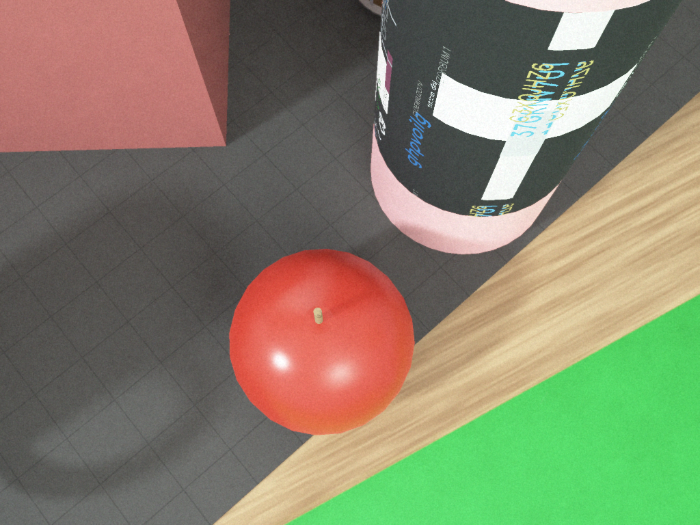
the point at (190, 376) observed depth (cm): 27.1
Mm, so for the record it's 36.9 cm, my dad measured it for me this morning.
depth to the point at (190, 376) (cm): 36.9
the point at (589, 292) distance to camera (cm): 38.7
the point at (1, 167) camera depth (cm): 40.8
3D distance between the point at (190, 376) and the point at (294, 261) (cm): 9.8
